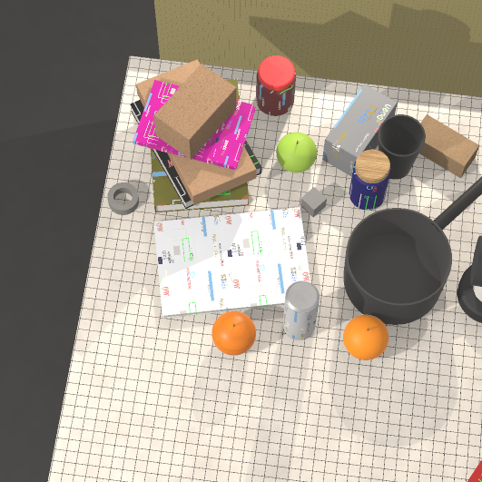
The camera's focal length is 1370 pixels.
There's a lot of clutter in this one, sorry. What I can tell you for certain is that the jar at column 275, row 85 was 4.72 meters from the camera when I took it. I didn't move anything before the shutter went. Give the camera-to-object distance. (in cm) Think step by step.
Depth = 472.0 cm, as given
Answer: 472.0 cm
